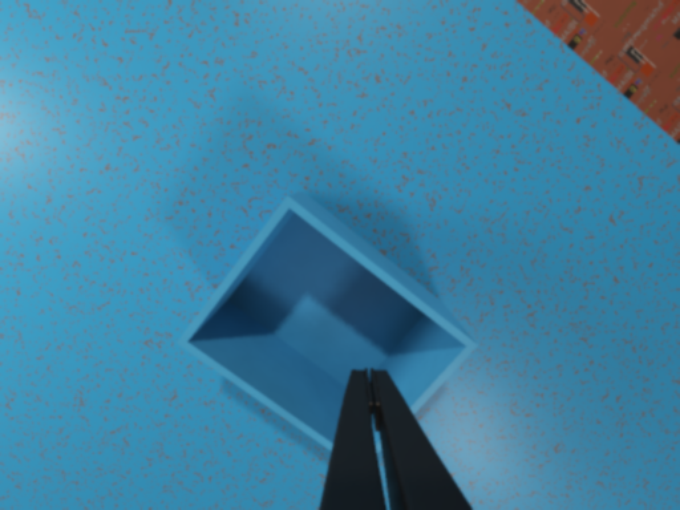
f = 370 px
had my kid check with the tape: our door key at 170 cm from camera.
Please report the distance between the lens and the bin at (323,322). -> 31.3 cm
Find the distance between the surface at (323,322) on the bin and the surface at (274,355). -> 5 cm
